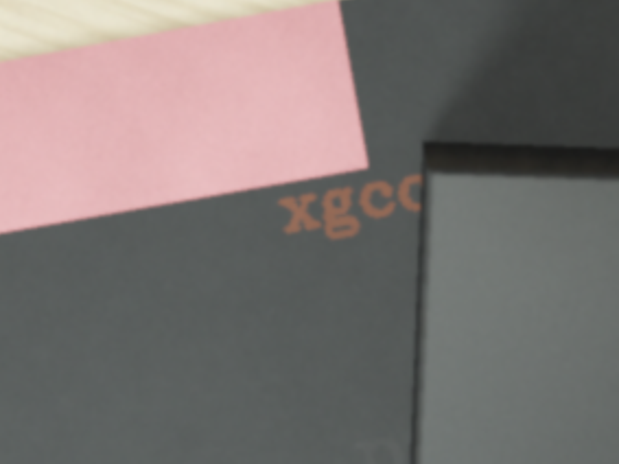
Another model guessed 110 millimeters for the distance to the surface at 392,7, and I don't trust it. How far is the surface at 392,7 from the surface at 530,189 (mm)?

92 millimeters.

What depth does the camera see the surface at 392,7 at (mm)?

224 millimeters.

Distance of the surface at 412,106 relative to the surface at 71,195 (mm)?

80 millimeters.

